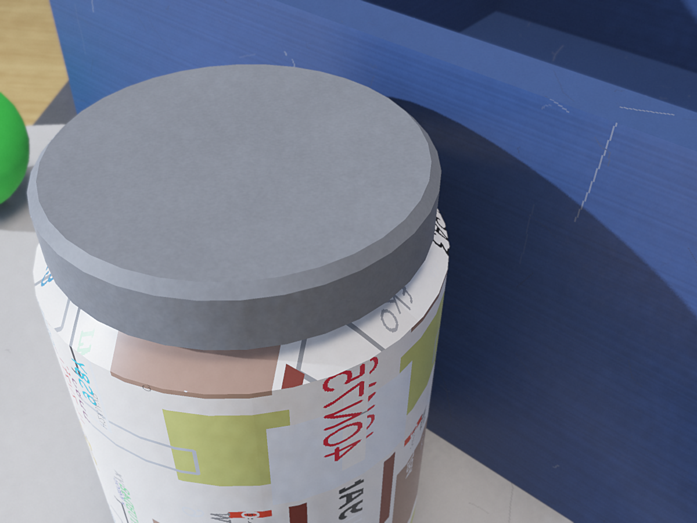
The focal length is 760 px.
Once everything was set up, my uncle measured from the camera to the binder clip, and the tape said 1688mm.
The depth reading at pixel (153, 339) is 123mm.
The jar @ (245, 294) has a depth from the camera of 115mm.
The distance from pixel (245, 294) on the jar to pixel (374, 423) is 44mm.
